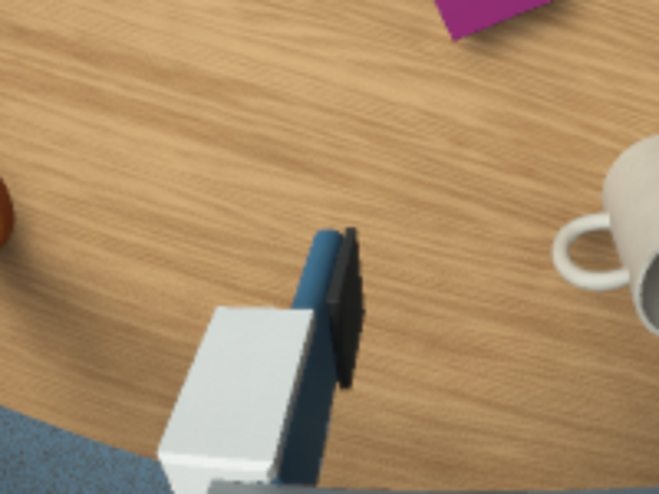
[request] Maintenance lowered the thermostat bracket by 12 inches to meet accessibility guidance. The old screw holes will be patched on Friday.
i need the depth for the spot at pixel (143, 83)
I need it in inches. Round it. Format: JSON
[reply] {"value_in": 17}
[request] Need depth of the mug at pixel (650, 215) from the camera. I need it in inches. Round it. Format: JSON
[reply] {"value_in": 13}
